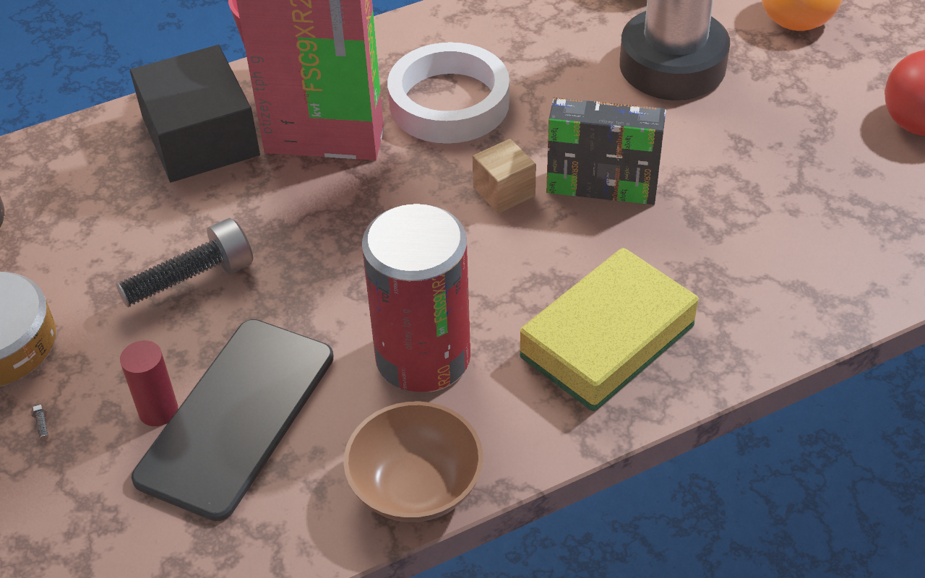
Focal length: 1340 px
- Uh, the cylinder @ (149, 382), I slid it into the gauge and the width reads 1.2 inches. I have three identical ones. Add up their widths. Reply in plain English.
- That would be 3.6 inches.
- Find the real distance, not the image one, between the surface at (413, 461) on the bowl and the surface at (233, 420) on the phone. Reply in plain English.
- It comes to 5.7 inches.
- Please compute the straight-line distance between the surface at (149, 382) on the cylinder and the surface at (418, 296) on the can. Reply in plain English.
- It comes to 8.5 inches.
